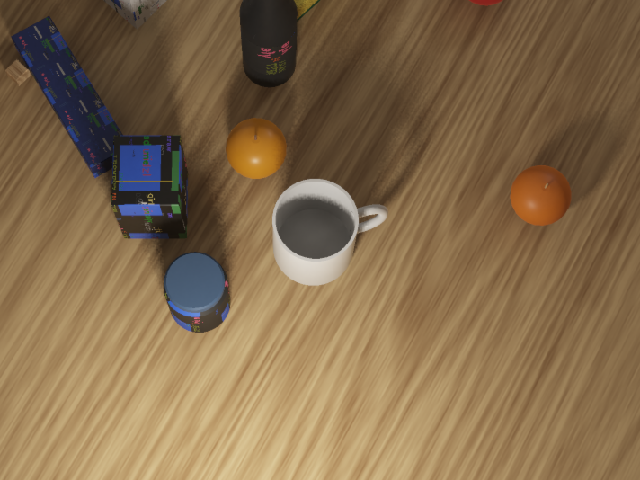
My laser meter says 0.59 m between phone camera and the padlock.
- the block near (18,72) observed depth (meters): 1.58
